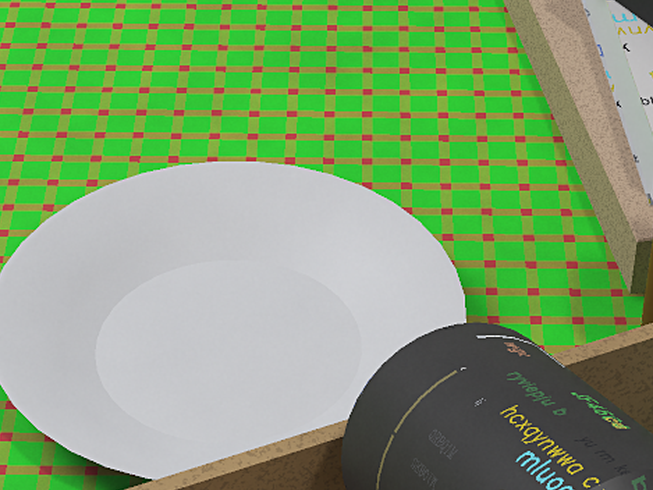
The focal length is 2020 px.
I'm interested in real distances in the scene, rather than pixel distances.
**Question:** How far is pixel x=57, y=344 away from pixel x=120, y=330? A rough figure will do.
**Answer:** That's roughly 3 centimeters.

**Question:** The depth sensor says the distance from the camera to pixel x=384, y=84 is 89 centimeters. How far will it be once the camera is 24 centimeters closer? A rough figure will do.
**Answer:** That would be 65 centimeters.

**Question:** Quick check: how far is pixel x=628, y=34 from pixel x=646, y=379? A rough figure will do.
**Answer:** 20 centimeters

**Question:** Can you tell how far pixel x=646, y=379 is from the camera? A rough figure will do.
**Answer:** That's 67 centimeters.

